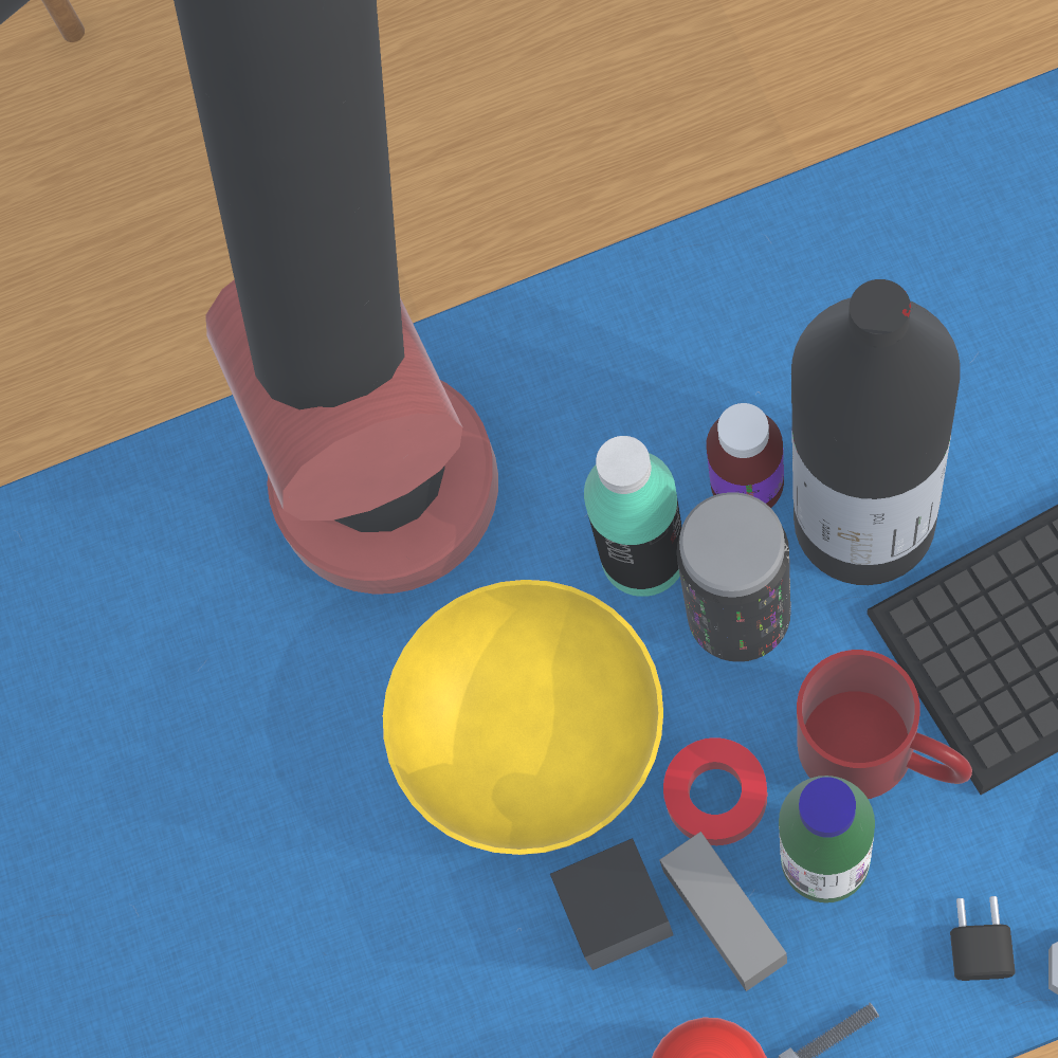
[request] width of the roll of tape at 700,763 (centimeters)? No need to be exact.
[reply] 6
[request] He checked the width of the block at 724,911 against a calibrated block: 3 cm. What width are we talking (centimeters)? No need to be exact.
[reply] 3
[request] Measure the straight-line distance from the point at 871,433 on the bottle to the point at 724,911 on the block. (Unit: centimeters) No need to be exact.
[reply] 30
